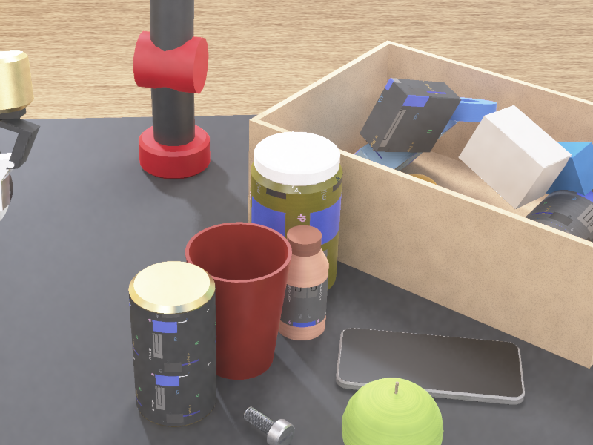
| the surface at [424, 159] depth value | 122.8 cm |
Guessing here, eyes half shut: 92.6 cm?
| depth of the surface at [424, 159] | 122.8 cm |
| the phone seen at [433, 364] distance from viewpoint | 91.2 cm |
